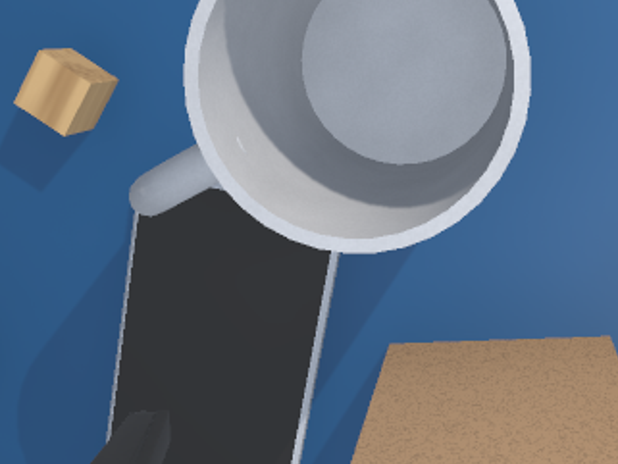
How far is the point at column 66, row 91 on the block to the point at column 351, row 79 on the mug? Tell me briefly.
About 8.7 centimeters.
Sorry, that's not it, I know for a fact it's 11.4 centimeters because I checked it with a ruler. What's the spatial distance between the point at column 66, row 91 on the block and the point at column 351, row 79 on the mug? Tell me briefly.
You said it's 11.4 centimeters.
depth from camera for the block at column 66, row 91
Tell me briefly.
Depth: 32.3 centimeters.
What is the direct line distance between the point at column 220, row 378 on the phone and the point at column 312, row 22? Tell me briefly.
It comes to 15.7 centimeters.
